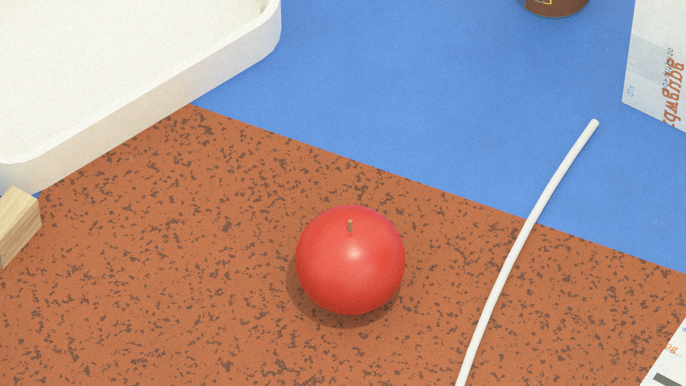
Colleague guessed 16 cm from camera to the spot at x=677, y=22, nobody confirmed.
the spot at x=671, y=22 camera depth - 162 cm
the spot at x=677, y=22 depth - 162 cm
